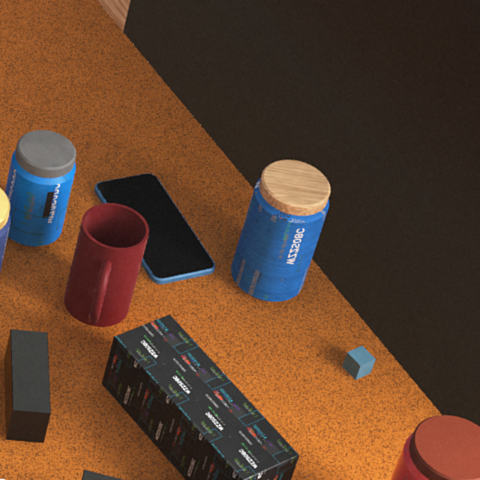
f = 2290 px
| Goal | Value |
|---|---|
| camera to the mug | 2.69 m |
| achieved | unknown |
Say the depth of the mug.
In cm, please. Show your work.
Physical size ≈ 12.6 cm
Edges: (90, 324), (120, 204)
Size in pixels = sqrt((120 - 90)^2 + (324 - 204)^2) = 124 px
Depth = focal length * physical size / size in pixels = 2290 * 12.6 / 124 = 232.7 cm
